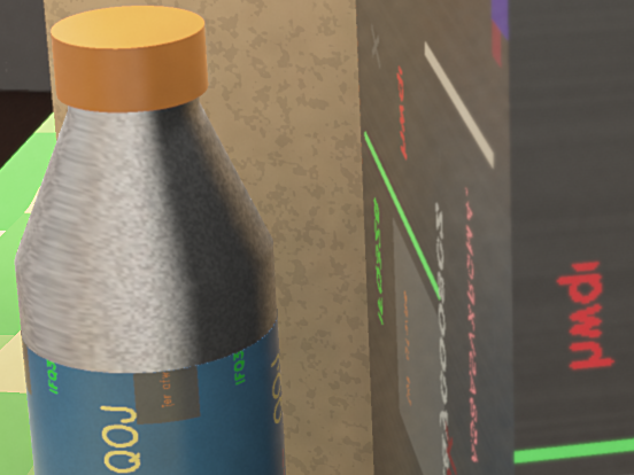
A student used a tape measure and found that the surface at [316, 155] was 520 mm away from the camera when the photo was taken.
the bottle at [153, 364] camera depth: 458 mm.
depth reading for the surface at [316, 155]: 520 mm.
